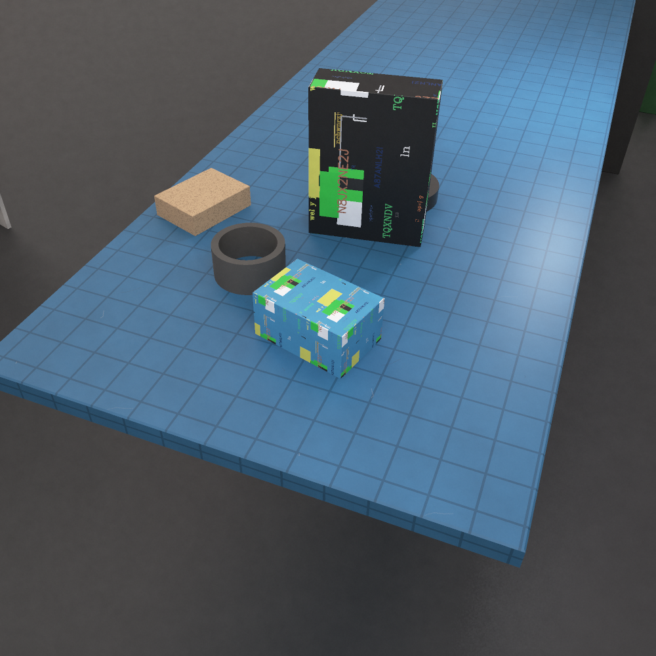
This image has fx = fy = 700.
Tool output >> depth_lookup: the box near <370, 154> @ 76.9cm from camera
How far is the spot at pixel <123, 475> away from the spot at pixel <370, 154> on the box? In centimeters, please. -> 88.7cm.
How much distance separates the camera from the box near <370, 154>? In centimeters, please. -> 76.9cm.
